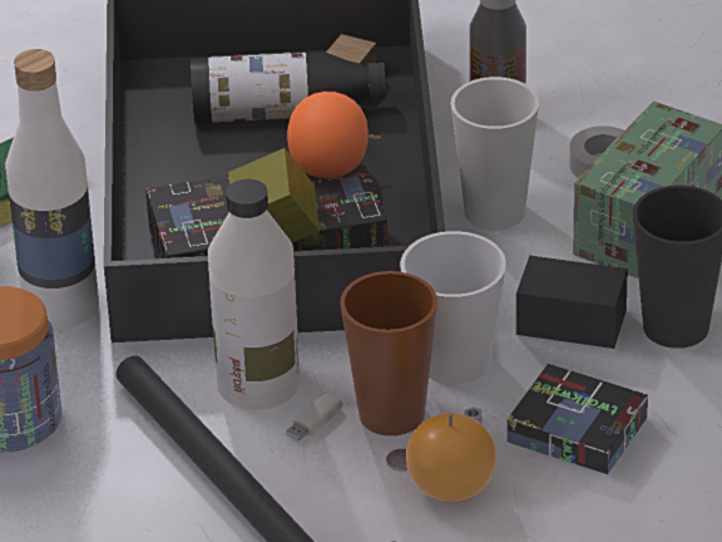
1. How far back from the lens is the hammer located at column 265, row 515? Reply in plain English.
Maybe 2.35 meters.
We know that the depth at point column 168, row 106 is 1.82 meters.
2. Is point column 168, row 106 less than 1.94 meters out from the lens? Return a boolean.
true
